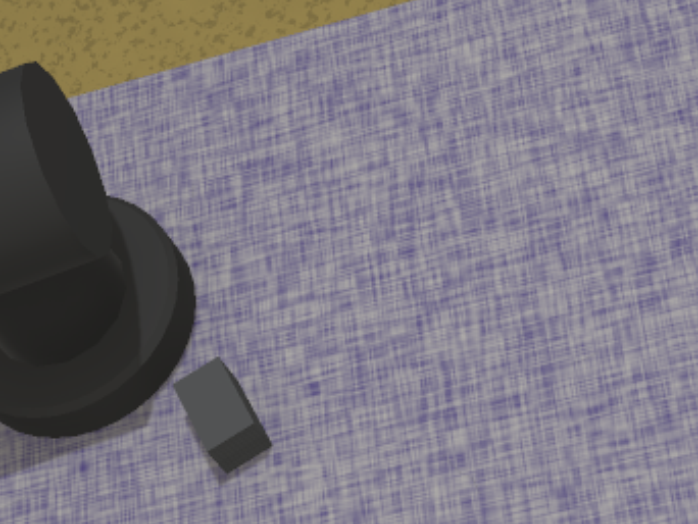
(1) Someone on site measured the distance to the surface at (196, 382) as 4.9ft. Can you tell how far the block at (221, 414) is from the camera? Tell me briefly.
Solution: 4.8ft.
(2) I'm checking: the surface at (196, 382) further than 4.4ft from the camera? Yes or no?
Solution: Yes
